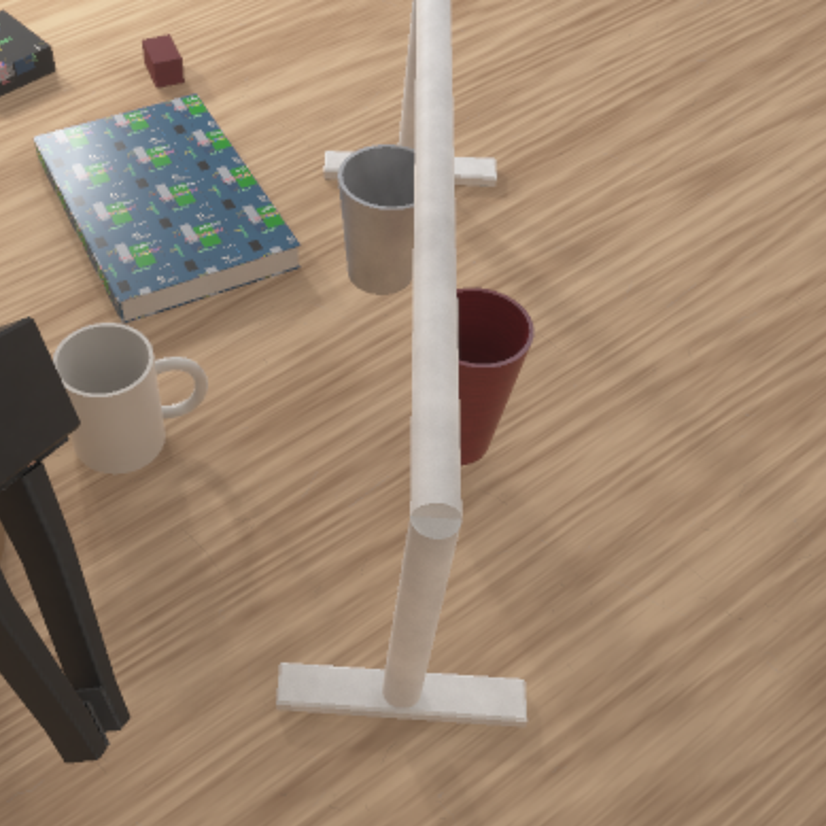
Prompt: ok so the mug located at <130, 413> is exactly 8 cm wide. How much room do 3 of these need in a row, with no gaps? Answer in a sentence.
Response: Going by the figure you gave, it's 24 cm.

